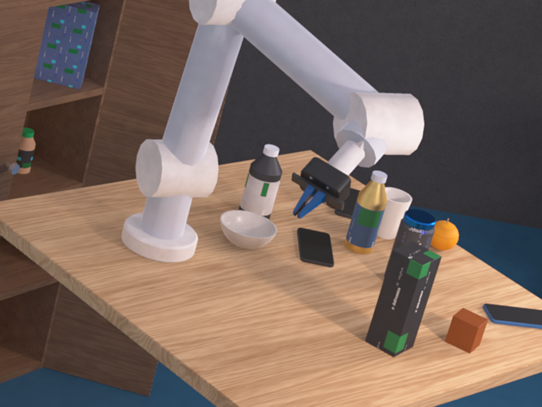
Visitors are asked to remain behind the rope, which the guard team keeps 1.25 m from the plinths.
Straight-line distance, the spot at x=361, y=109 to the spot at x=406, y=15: 2.81 m.
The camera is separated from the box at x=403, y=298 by 3.47 m.
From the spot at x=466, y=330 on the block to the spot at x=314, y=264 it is 0.36 m.
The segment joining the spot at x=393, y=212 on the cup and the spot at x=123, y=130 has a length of 0.92 m.
